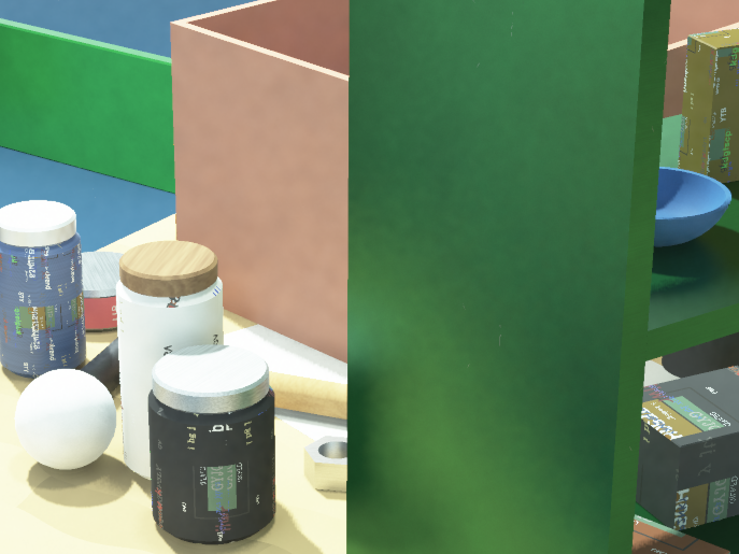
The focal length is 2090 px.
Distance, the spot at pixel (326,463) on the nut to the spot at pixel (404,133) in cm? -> roughly 30.6 cm
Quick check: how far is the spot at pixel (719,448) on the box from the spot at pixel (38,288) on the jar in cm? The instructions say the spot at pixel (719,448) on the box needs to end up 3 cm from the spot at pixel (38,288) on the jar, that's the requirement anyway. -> I get 50.7 cm.
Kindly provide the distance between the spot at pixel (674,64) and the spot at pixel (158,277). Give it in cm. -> roughly 45.9 cm
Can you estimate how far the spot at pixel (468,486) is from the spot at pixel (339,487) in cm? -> The distance is about 22.1 cm.
